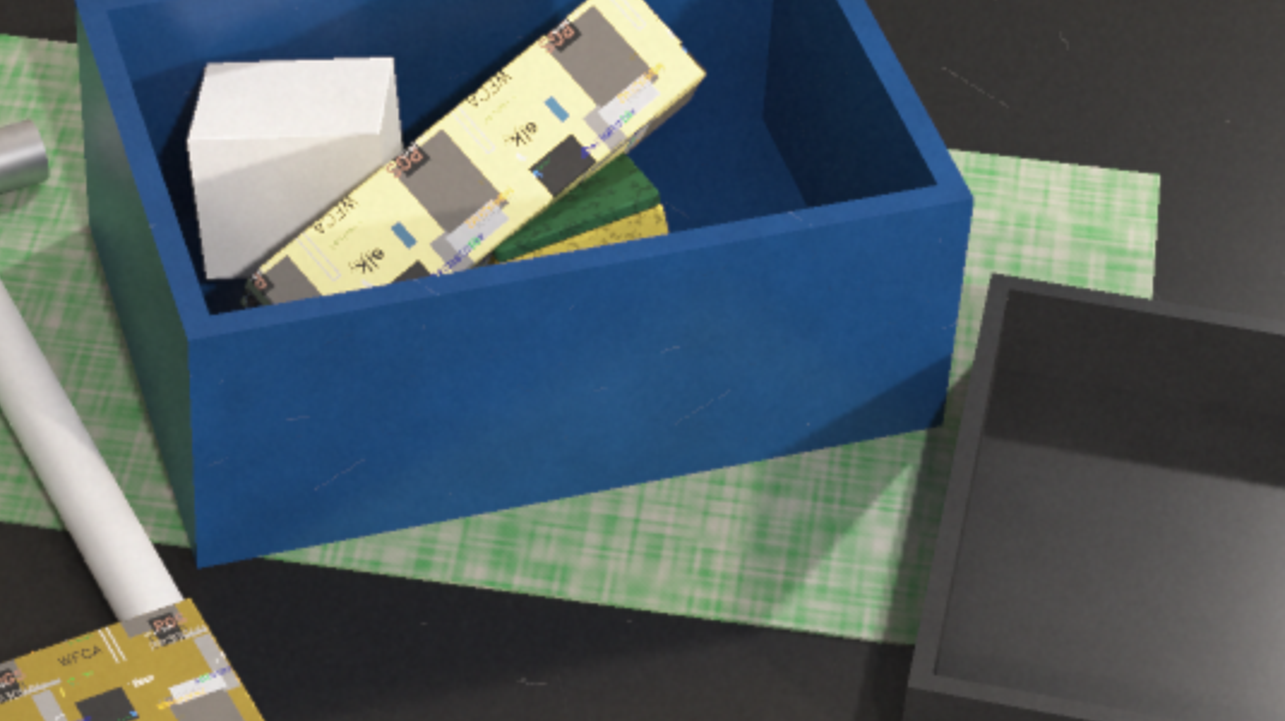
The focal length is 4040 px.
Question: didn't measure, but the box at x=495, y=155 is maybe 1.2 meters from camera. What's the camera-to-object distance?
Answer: 1.53 meters

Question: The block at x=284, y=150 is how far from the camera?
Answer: 1.56 meters

